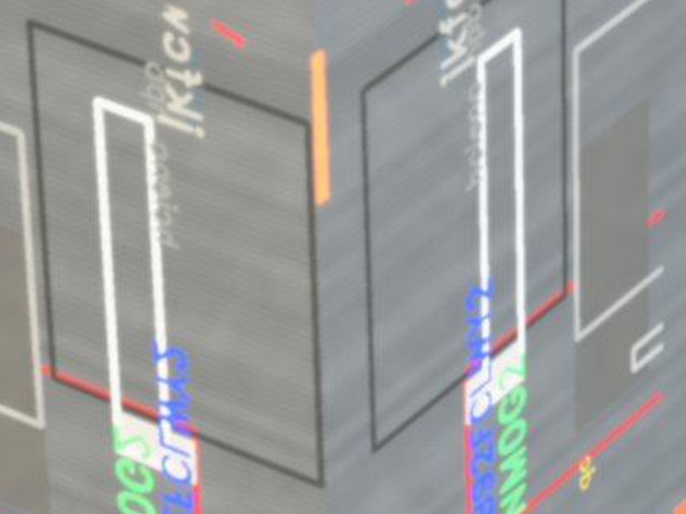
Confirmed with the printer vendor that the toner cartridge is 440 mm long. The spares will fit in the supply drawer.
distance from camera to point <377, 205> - 365 mm
